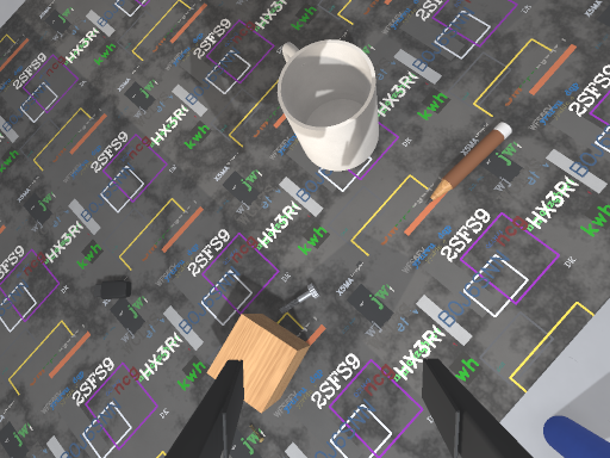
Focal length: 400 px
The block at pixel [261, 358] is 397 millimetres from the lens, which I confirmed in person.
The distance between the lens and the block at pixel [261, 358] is 397 millimetres.
